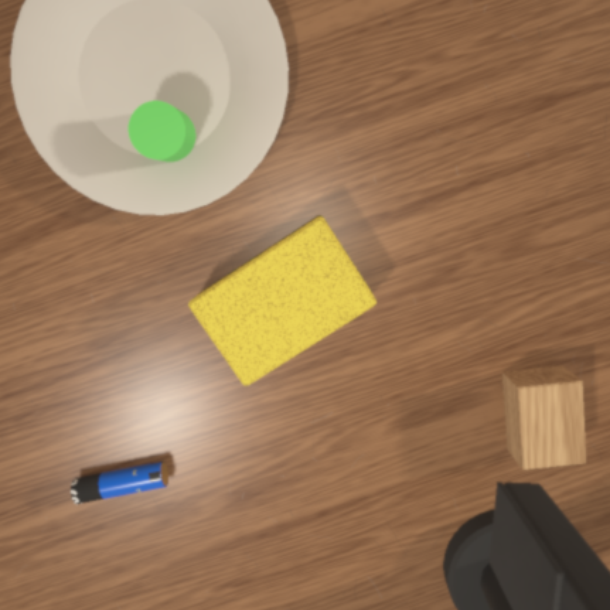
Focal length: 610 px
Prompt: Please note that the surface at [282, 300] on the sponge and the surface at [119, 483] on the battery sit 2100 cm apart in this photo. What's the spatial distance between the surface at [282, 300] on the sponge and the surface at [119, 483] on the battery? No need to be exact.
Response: Roughly 18 cm. The 2100 cm figure must have the wrong number or unit.

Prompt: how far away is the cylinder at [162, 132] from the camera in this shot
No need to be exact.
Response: ~37 cm

